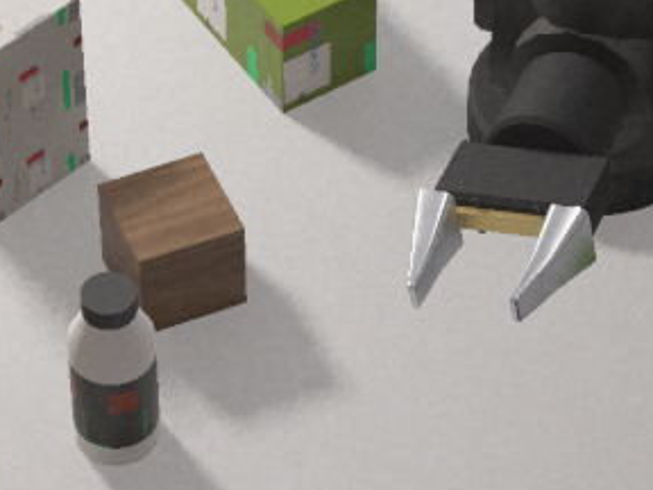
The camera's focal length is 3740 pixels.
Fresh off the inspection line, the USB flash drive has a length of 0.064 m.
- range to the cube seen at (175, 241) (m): 2.1
